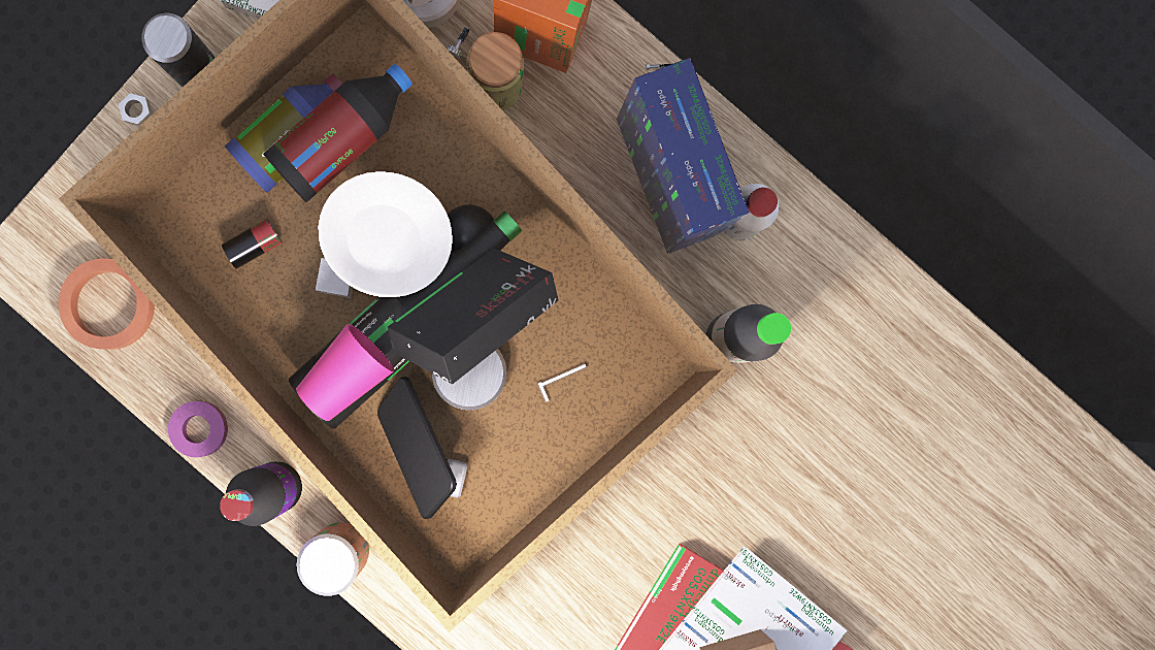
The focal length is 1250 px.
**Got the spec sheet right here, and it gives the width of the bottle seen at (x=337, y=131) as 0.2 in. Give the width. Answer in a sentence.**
I think there's been a mix-up: it looks like 0.2 feet, not 0.2 in.

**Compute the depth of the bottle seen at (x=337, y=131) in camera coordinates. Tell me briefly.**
Roughly 4.4 feet.

